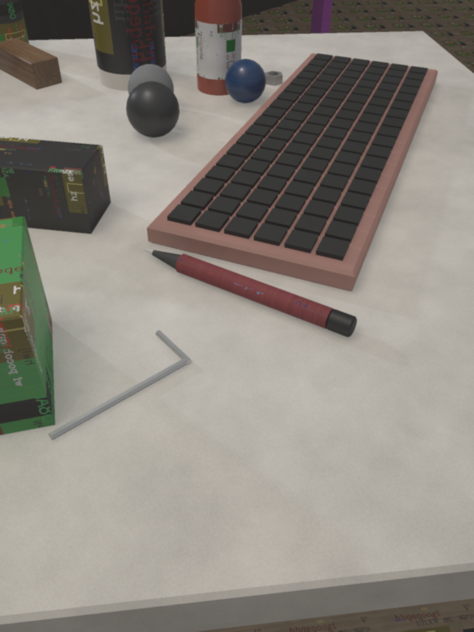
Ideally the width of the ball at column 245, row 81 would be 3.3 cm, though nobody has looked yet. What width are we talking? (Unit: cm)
Roughly 3.6 cm
